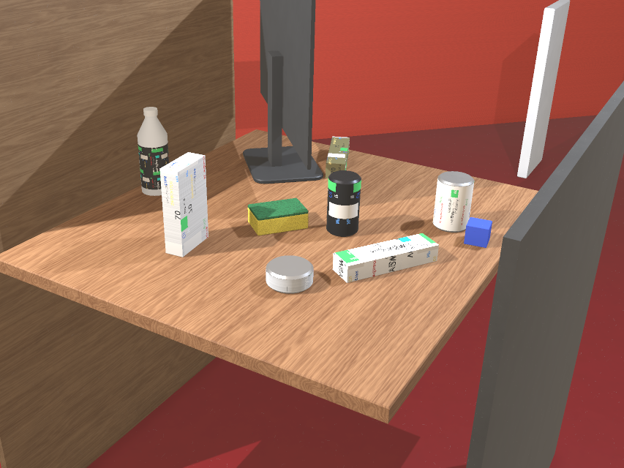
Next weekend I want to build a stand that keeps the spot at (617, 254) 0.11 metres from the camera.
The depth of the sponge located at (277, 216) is 1.49 metres.
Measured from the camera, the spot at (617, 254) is 3.07 metres away.
